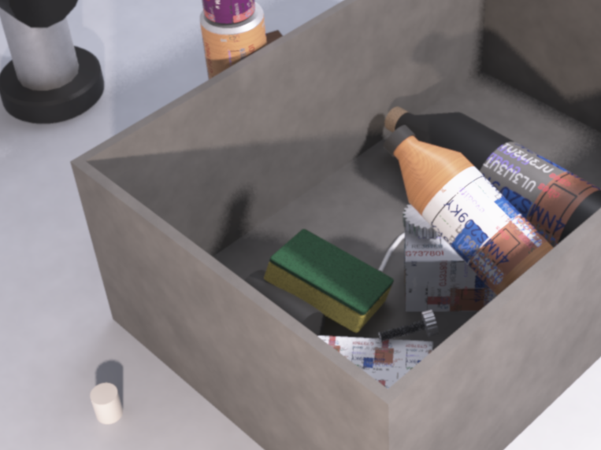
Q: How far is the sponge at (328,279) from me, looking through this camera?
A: 113 cm.
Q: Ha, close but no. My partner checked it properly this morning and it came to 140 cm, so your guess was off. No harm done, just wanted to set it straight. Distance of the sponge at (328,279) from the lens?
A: 140 cm.
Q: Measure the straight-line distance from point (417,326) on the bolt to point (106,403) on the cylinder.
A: 37 cm.
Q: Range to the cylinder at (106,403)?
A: 132 cm.
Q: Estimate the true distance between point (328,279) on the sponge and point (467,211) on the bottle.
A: 22 cm.
